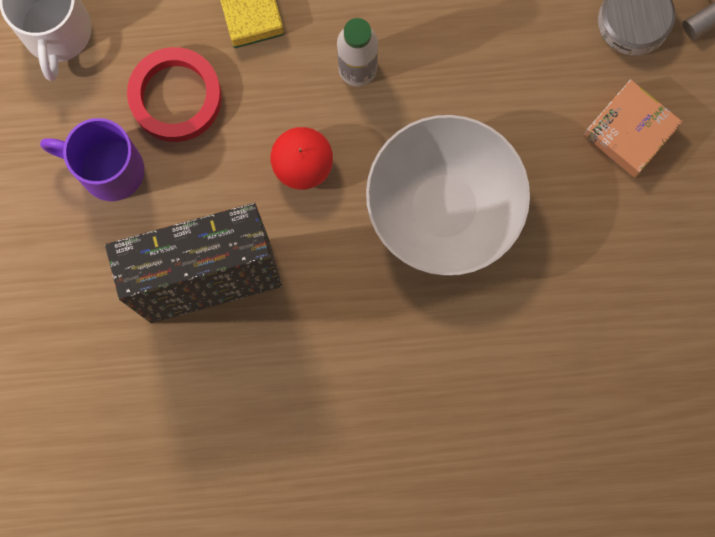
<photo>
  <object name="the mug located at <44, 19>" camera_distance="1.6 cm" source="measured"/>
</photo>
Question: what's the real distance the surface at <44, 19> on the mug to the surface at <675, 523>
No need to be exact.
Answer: 0.9 m

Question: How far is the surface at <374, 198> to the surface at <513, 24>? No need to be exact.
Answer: 0.3 m

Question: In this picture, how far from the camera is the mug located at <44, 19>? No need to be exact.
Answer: Roughly 1.6 m. The 1.6 cm figure must have the wrong number or unit.

